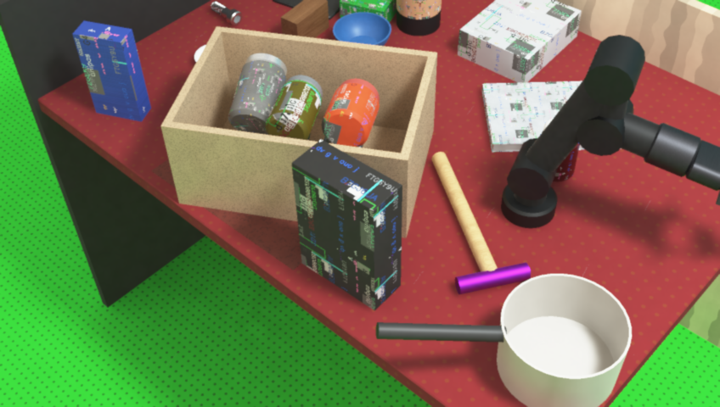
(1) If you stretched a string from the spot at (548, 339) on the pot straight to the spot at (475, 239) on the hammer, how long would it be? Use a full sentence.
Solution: The 3D distance between the spot at (548, 339) on the pot and the spot at (475, 239) on the hammer comes to 0.2 metres.
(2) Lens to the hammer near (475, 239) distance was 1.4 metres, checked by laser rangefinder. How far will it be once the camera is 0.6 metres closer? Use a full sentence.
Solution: That would be 0.8 metres.
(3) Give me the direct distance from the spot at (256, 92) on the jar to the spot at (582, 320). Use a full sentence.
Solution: Measured in 3D, the distance from the spot at (256, 92) on the jar to the spot at (582, 320) is 0.6 metres.
